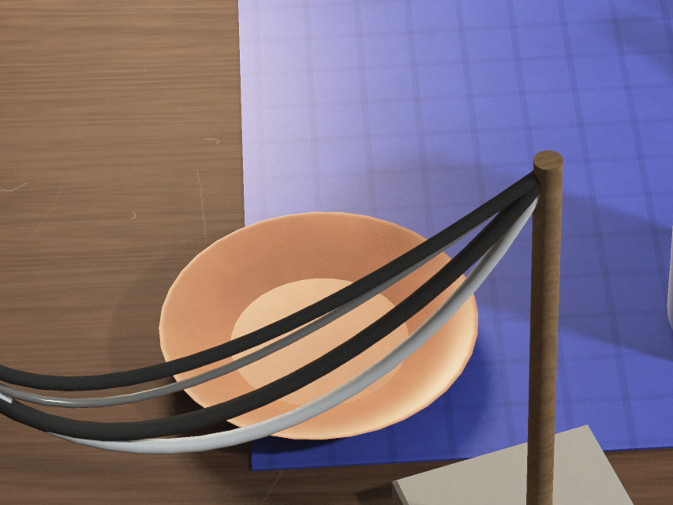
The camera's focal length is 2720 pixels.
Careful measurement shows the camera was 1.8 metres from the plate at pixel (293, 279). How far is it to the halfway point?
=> 0.9 metres
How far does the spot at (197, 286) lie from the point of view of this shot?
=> Approximately 1.779 metres
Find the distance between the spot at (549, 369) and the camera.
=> Approximately 1.504 metres
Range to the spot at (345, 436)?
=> Approximately 1.674 metres
